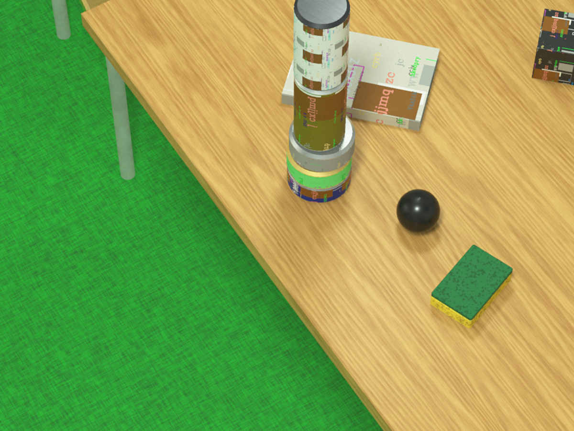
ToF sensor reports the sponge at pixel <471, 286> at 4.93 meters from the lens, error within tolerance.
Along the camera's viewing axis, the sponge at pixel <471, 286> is 4.93 meters out.
